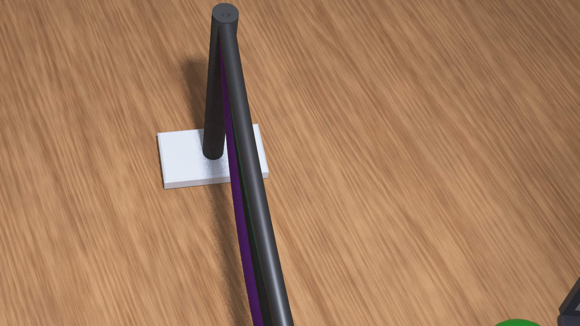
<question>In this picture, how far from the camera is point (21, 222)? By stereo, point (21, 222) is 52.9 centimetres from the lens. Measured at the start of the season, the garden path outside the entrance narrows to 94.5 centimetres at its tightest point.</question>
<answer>52.9 centimetres.</answer>
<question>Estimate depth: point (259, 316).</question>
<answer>Depth: 43.7 centimetres.</answer>
